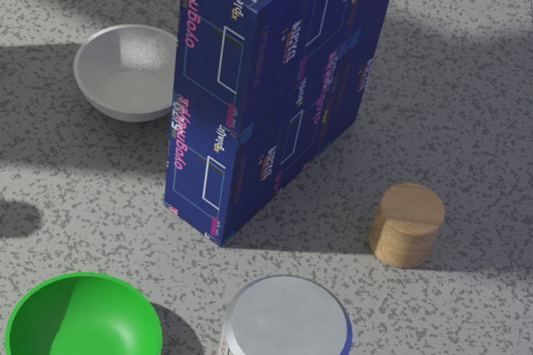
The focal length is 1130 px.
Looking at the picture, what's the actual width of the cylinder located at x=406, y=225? 4.4 centimeters.
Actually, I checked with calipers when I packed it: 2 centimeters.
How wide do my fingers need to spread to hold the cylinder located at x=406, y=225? 2 centimeters.
